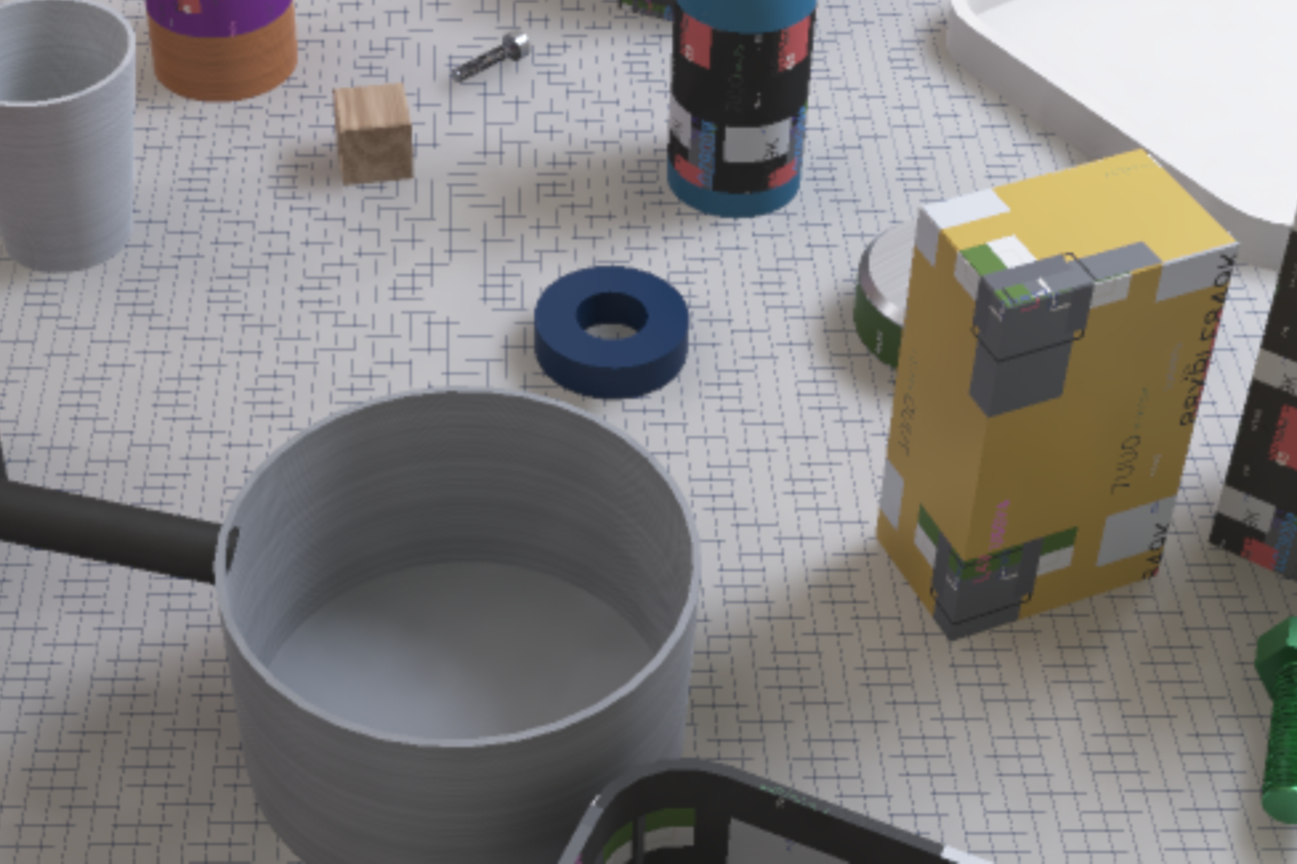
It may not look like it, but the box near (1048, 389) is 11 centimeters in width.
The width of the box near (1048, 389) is 11 centimeters.
